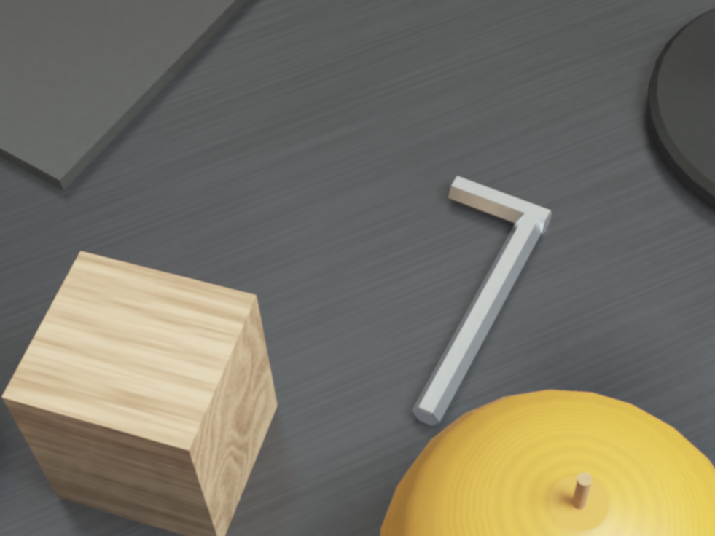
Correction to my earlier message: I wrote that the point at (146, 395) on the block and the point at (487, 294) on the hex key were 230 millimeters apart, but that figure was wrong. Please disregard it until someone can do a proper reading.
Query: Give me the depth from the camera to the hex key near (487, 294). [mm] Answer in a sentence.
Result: Measured from the camera, the hex key near (487, 294) is 333 millimeters away.
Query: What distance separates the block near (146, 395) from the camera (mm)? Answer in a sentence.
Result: The distance from the camera to the block near (146, 395) is 269 millimeters.
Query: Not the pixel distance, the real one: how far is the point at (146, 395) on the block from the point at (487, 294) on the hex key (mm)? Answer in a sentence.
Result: The vector from the point at (146, 395) on the block to the point at (487, 294) on the hex key has a length of 103 millimeters.
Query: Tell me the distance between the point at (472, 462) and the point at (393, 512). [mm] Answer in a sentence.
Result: The vector from the point at (472, 462) to the point at (393, 512) has a length of 21 millimeters.
